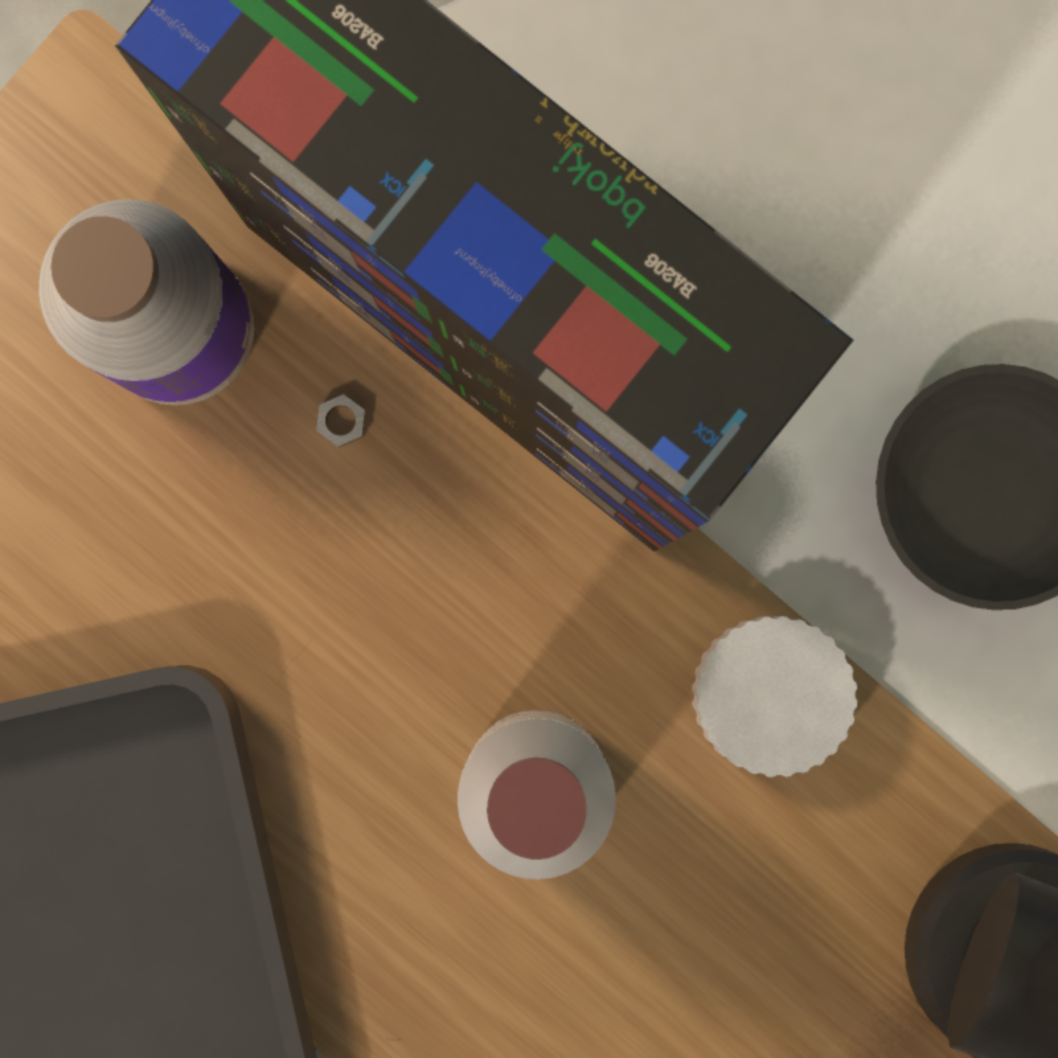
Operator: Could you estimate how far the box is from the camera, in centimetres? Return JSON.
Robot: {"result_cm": 65.5}
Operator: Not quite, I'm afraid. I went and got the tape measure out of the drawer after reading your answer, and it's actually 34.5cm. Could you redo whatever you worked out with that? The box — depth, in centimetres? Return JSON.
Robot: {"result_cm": 34.5}
